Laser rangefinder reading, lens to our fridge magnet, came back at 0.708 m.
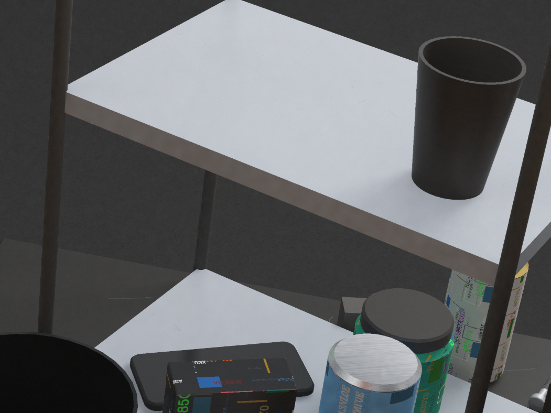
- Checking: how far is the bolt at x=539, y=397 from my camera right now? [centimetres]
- 139.8 cm
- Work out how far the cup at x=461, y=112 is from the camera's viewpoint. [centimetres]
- 106.4 cm
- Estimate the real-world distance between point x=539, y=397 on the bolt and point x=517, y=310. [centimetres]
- 8 cm
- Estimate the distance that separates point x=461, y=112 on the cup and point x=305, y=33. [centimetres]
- 28.8 cm
